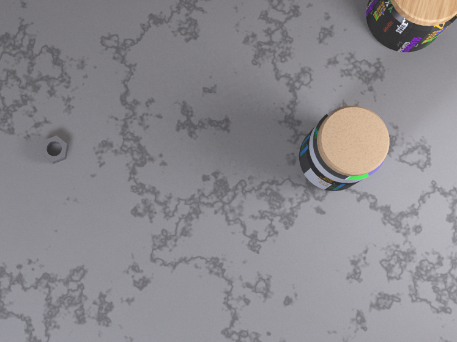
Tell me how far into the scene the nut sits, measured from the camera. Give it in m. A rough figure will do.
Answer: Approximately 0.9 m.
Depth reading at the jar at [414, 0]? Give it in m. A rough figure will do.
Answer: Approximately 0.83 m.
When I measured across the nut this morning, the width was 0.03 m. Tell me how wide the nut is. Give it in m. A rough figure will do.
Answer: 0.03 m.
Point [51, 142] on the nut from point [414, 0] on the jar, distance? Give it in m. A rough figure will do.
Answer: Approximately 0.39 m.
